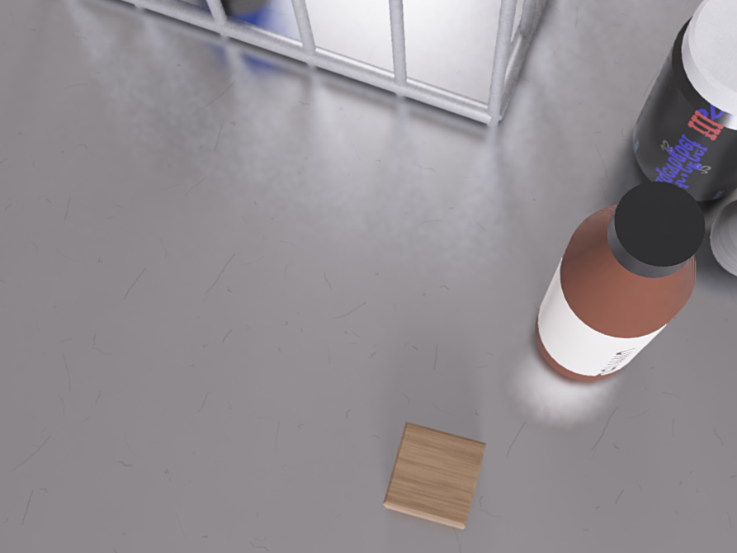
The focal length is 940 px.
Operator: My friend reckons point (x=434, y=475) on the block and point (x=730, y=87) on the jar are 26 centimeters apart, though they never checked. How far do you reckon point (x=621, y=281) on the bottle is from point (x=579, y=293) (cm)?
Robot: 2.3 centimeters
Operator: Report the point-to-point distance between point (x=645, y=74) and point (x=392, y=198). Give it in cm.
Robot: 15.1 centimeters
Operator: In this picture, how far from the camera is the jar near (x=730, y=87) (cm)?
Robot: 36.8 centimeters
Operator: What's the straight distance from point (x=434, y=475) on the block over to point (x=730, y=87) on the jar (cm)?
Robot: 20.2 centimeters
